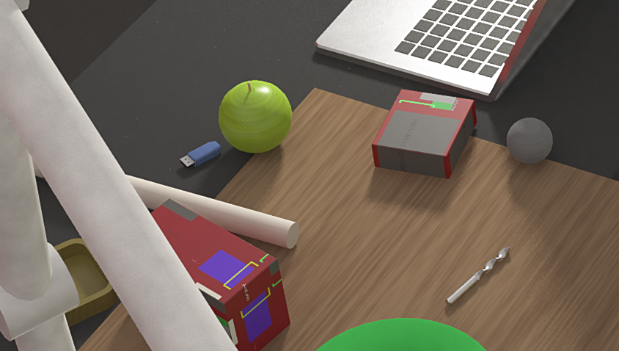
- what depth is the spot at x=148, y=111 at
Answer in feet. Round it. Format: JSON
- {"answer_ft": 7}
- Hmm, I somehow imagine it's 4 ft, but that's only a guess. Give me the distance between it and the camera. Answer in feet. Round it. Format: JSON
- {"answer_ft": 7}
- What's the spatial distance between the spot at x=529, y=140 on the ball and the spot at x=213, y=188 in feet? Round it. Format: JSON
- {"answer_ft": 1}
